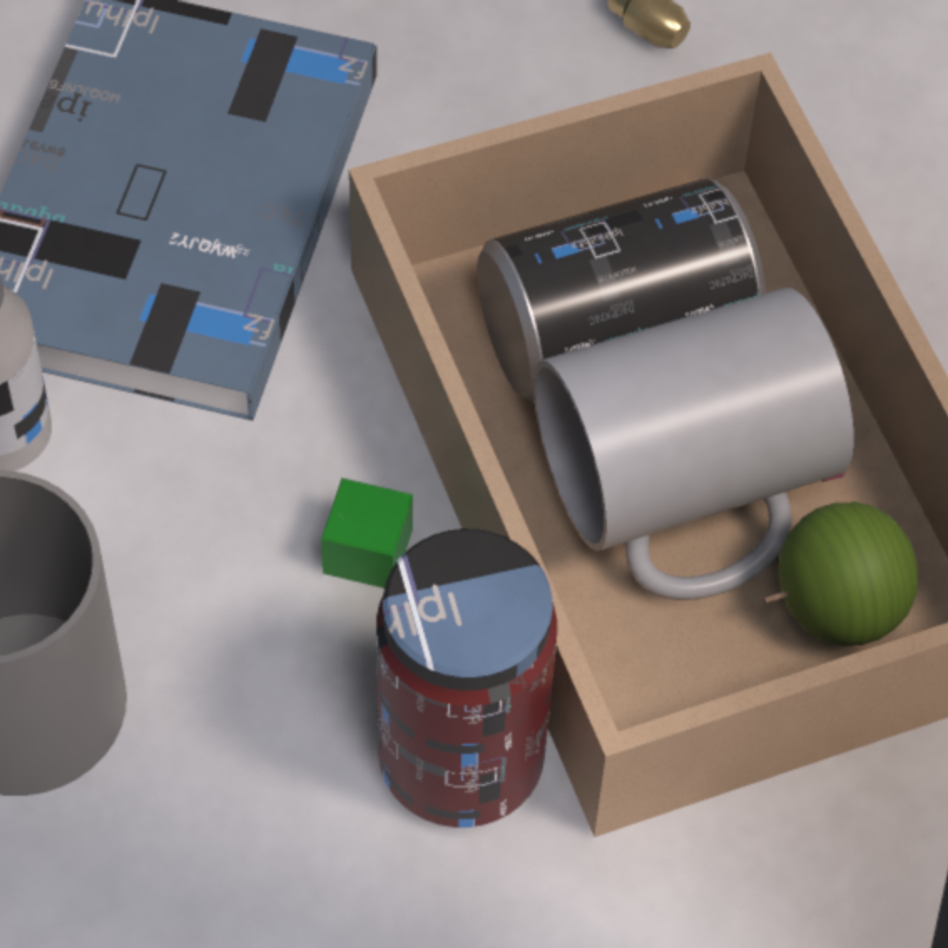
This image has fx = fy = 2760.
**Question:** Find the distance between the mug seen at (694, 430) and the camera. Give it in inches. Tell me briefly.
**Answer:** Measured from the camera, the mug seen at (694, 430) is 43.8 inches away.

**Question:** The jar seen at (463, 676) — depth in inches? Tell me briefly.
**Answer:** Measured from the camera, the jar seen at (463, 676) is 39.7 inches away.

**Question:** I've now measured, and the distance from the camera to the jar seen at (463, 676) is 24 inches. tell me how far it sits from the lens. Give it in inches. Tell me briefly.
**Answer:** The jar seen at (463, 676) sits 24 inches from the camera.

